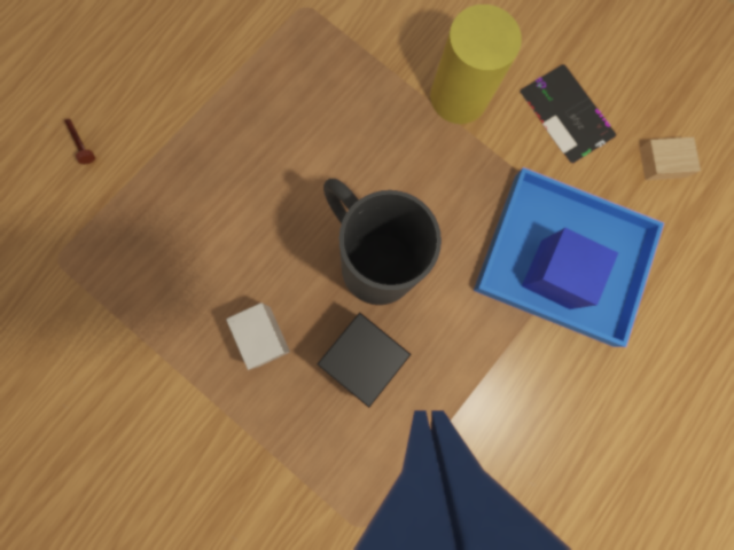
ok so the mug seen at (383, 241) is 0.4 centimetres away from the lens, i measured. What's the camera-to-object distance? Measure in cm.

0.4 centimetres can't be right. It looks like about 40.7 centimetres.

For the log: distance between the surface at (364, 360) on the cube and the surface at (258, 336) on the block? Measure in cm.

Around 8.2 centimetres.

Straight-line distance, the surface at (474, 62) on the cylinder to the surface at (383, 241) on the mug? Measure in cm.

About 15.6 centimetres.

